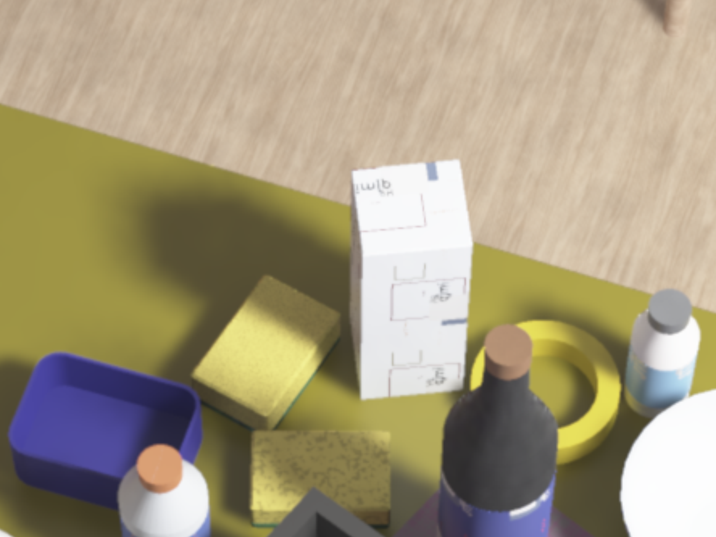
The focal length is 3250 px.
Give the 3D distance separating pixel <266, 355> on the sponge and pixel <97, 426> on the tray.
0.13 m.
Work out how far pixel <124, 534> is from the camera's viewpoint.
2.22 m.
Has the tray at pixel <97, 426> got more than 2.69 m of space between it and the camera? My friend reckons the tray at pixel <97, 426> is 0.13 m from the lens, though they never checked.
No.
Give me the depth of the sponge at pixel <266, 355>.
2.33 m.
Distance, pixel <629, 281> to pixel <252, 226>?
1.15 m.
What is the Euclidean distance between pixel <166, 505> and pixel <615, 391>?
0.36 m.
